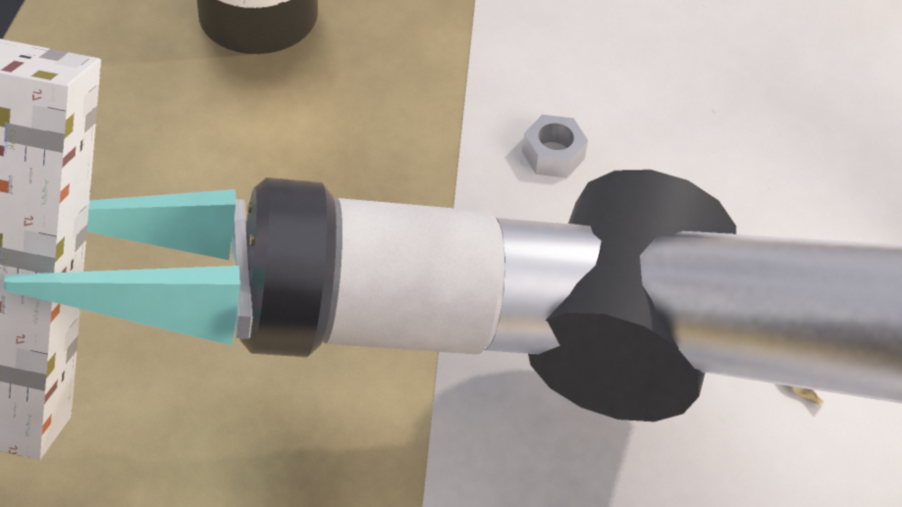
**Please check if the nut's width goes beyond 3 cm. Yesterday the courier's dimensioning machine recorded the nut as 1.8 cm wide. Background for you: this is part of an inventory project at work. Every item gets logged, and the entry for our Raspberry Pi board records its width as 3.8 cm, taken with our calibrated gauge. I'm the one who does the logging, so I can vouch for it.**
no

